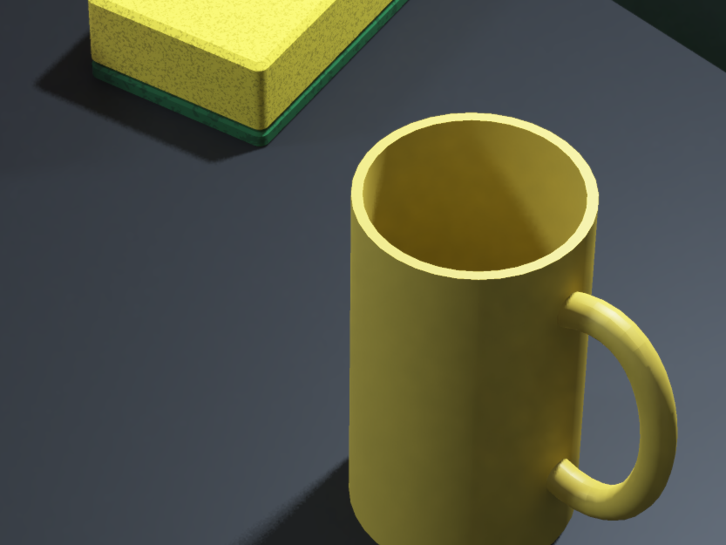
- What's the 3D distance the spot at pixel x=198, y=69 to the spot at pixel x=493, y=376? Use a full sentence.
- The straight-line distance between the spot at pixel x=198, y=69 and the spot at pixel x=493, y=376 is 216 millimetres.
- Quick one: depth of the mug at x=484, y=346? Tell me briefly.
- The mug at x=484, y=346 is at a depth of 921 millimetres.
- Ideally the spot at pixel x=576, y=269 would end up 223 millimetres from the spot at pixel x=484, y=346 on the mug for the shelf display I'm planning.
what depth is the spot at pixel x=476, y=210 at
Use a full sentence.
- The z-distance from the camera to the spot at pixel x=476, y=210 is 972 millimetres.
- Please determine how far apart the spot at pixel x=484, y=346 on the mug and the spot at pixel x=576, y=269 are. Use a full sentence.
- From the spot at pixel x=484, y=346 on the mug to the spot at pixel x=576, y=269 it is 32 millimetres.
